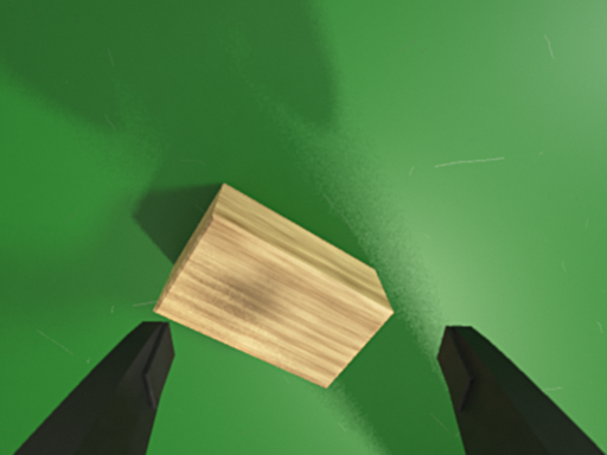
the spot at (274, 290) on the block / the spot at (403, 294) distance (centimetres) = 8
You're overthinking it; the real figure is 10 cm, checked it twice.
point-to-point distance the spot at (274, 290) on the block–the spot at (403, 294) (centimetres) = 10
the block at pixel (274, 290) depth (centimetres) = 19
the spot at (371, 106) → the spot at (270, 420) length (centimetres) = 23
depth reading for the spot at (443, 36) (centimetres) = 19
